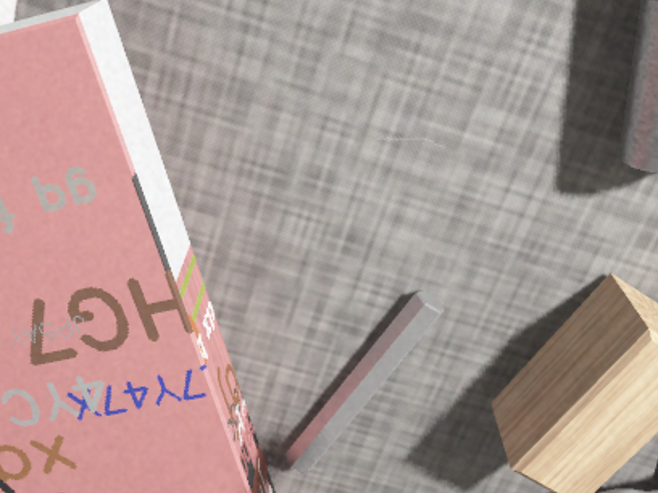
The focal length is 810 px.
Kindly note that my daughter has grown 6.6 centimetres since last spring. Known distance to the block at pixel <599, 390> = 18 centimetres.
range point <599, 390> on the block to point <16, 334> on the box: 13 centimetres
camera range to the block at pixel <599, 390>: 18 centimetres
